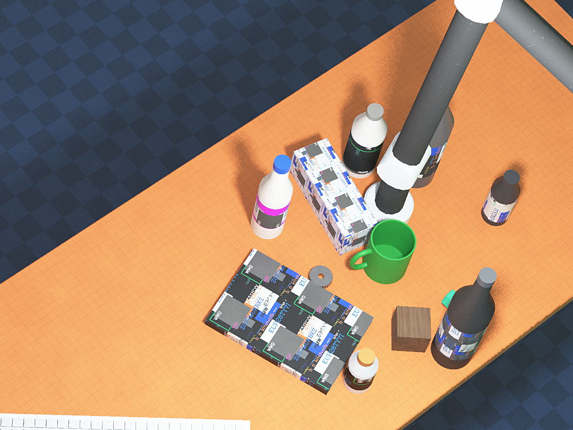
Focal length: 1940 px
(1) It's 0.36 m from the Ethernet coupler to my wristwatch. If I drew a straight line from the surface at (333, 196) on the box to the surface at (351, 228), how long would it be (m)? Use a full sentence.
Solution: Going straight from the surface at (333, 196) on the box to the surface at (351, 228) covers 0.07 m.
